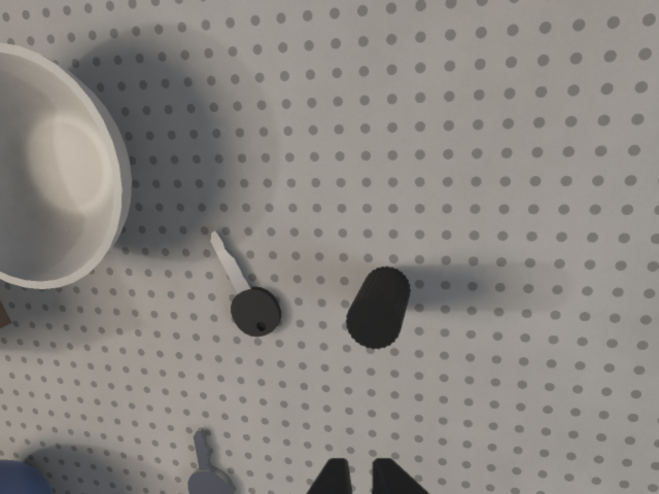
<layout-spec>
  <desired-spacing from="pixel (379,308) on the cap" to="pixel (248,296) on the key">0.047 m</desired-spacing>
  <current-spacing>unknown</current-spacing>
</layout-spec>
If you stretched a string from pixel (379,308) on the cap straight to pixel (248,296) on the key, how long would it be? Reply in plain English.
The 3D distance between pixel (379,308) on the cap and pixel (248,296) on the key comes to 0.063 m.

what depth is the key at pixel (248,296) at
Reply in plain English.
Seen from the camera, the key at pixel (248,296) lies at a depth of 0.197 m.

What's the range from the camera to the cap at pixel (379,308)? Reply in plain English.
The depth at the cap at pixel (379,308) is 0.154 m.

